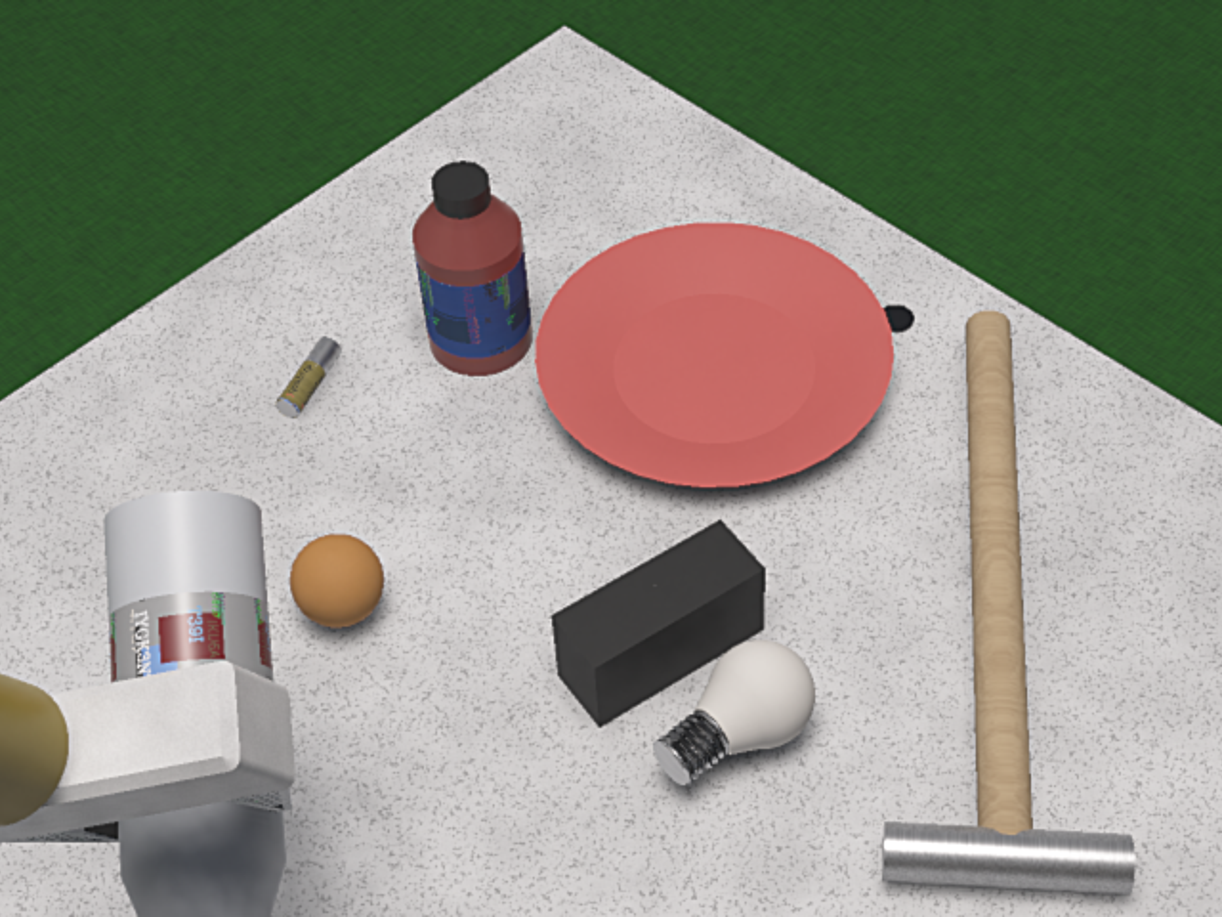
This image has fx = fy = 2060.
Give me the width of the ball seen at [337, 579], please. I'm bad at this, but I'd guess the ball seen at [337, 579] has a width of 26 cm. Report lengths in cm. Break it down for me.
Distance from the camera ≈ 100.5 cm
Opposite edges: (291, 579), (382, 579)
Apparent size = 382 - 291 = 91 px
Actual size = distance from the camera · apparent size / focal length = 100.5 · 91 / 2060 = 4.4 cm
